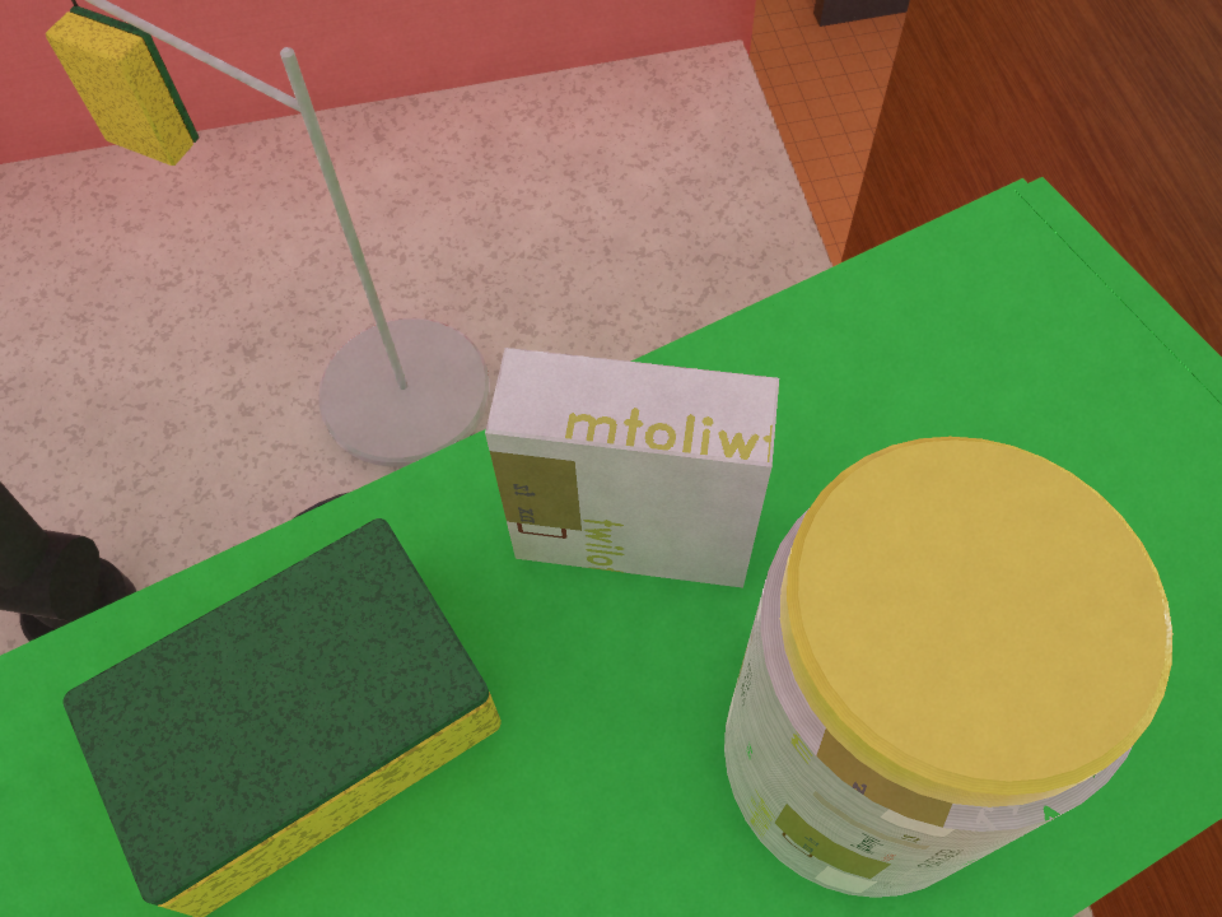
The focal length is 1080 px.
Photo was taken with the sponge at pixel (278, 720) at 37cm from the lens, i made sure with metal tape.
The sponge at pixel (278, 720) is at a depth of 37cm.
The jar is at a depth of 25.5cm.
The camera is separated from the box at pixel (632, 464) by 36cm.
